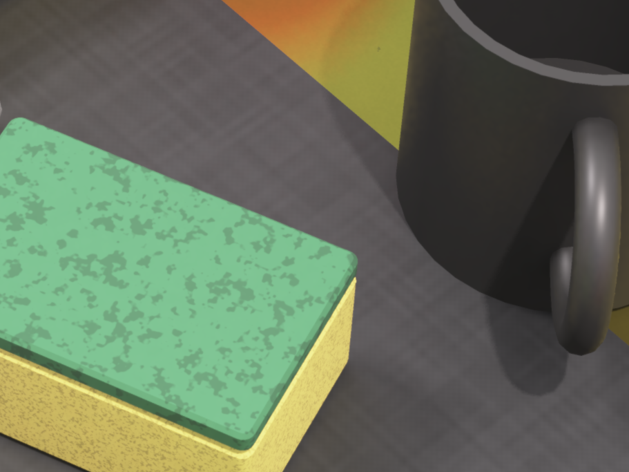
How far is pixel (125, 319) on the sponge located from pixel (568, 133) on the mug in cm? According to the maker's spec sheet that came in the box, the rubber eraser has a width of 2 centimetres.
My estimate is 10.3 cm.

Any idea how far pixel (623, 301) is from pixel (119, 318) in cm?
Approximately 12.6 cm.

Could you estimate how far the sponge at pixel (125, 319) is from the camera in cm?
75.8 cm or so.

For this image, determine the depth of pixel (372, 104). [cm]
Roughly 85.2 cm from the viewpoint.

